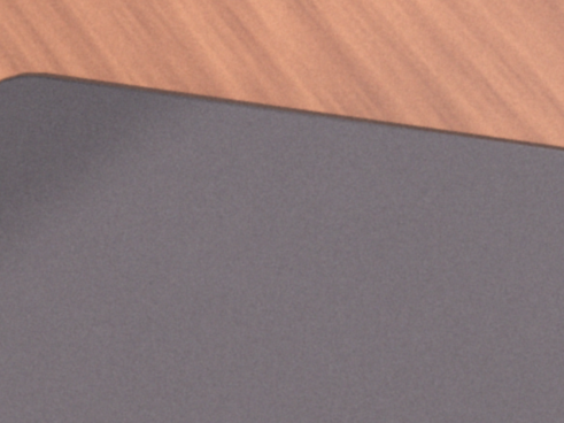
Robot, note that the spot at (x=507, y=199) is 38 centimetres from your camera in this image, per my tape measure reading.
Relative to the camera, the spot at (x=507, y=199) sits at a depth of 38 centimetres.
